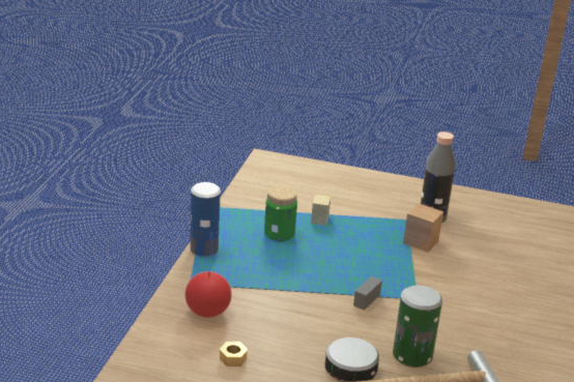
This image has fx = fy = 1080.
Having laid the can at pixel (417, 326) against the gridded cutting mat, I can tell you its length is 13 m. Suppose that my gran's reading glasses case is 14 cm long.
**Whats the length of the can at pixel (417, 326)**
It looks closer to 13 cm, so I'd double-check that 13 m.

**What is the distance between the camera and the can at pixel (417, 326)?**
roughly 171 cm

